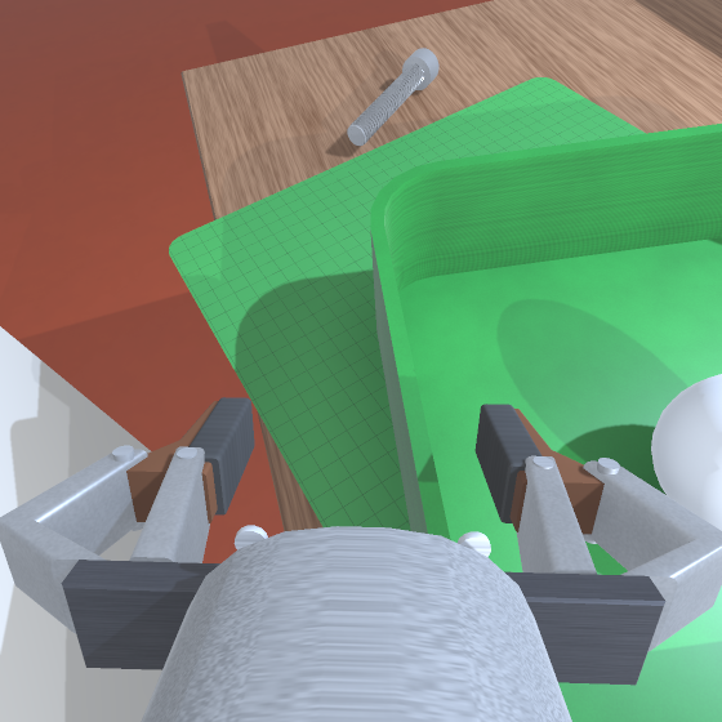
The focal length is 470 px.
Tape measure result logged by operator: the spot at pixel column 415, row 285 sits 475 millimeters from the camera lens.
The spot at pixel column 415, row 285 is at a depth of 475 millimeters.
